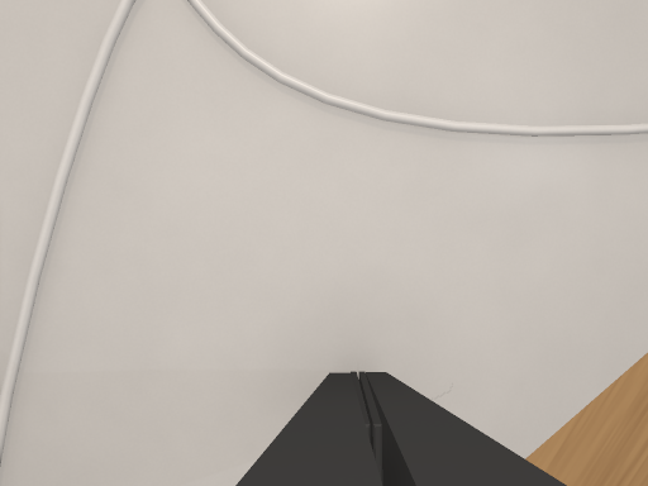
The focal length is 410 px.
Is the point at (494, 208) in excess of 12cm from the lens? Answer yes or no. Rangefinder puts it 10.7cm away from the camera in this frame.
no

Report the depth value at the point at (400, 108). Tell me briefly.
That's 10.2cm.

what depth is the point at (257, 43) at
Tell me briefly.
9.8cm from the camera.

